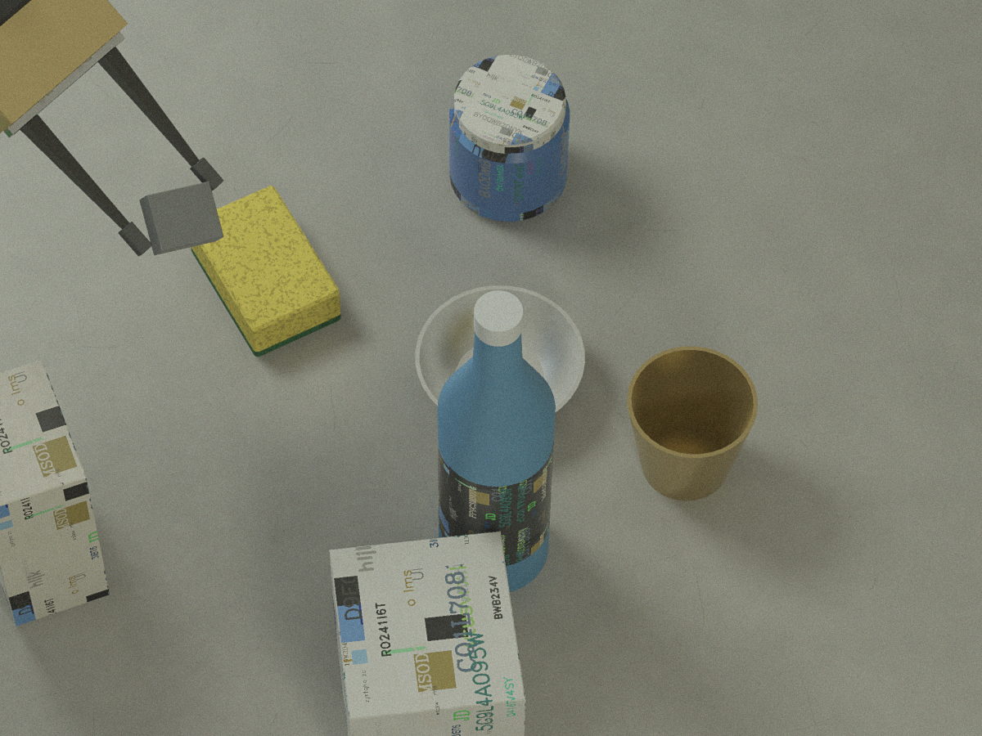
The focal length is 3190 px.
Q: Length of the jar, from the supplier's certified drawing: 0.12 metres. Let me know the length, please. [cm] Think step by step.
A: True span = 12.0 cm (given)
There's nothing to calculate: the length is 12.0 cm.
